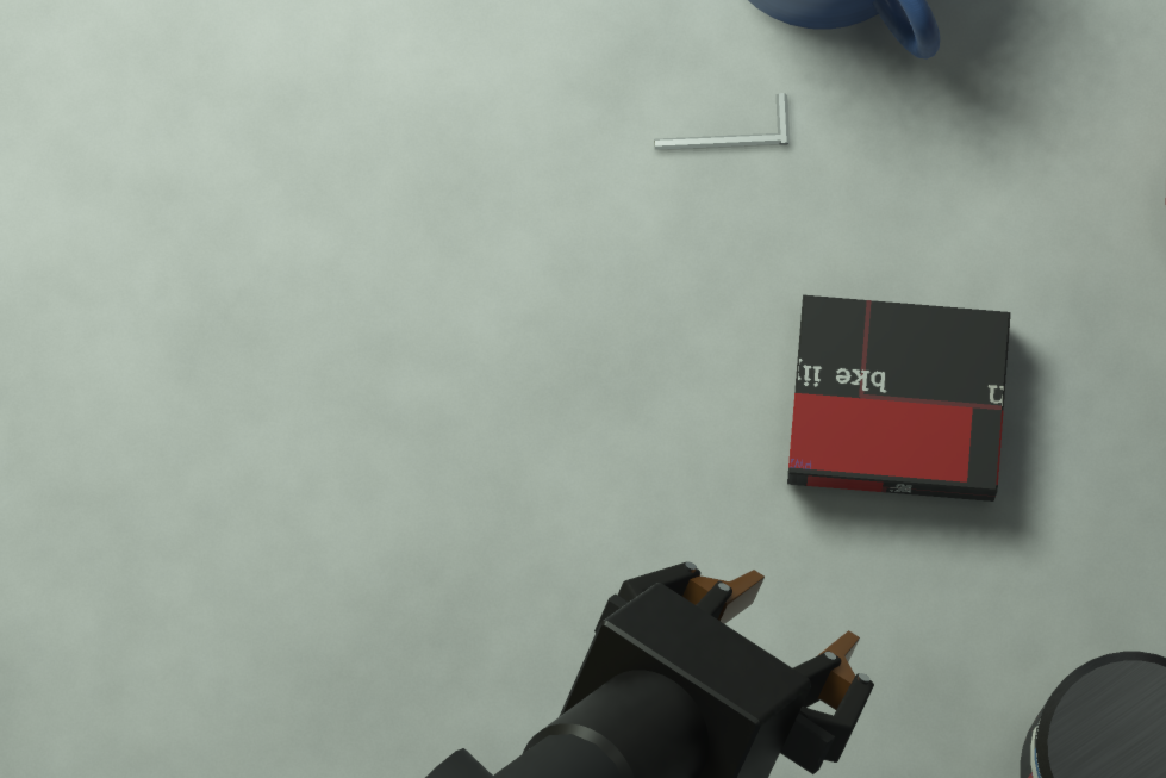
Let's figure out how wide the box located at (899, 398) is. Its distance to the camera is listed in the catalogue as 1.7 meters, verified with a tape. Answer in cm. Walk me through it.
Distance from the camera = 170.0 cm (your figure)
Opposite edges: (794, 389), (1003, 407)
Size in the image = √((1003 − 794)² + (407 − 389)²) = 210 px
Focal length ≈ 4430 px
Physical size = distance from the camera × size in the image / focal length = 170.0 × 210 / 4430 = 8.1 cm
